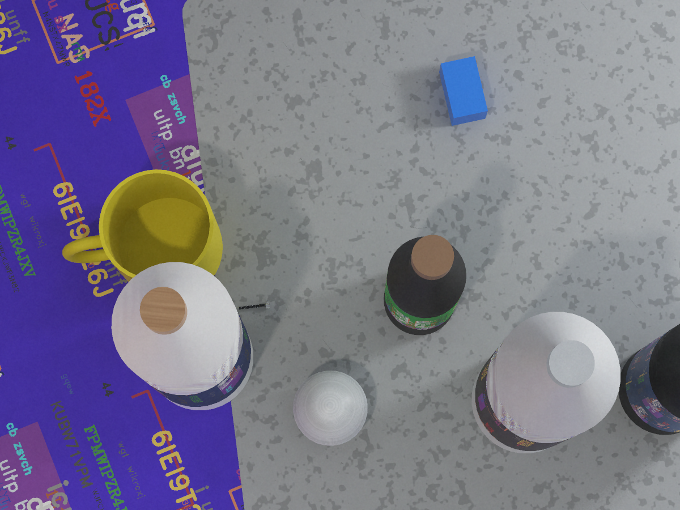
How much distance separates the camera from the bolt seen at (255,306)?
~1.47 metres.
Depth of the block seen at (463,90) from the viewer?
~1.48 metres.
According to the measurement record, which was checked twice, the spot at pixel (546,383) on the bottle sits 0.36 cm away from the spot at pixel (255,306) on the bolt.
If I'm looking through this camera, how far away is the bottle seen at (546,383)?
~1.18 metres.
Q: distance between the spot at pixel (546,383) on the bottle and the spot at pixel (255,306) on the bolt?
About 0.36 metres, going by the photo. Is 0.36 cm a typo?
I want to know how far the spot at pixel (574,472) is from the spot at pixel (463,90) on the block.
~0.33 metres.
